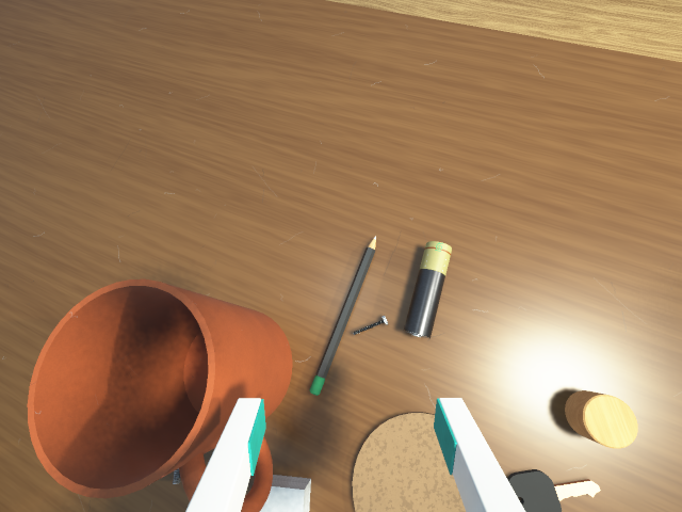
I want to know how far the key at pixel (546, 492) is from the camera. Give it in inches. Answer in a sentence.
The distance from the camera to the key at pixel (546, 492) is 7.4 inches.
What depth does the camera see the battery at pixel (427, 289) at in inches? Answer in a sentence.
In camera coordinates, the battery at pixel (427, 289) has a depth of 8.5 inches.
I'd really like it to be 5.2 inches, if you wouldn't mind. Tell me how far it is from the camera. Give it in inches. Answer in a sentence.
The camera sees the battery at pixel (427, 289) at a depth of 8.5 inches.
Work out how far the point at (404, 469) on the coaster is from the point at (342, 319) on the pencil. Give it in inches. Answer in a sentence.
Going straight from the point at (404, 469) on the coaster to the point at (342, 319) on the pencil covers 3.9 inches.
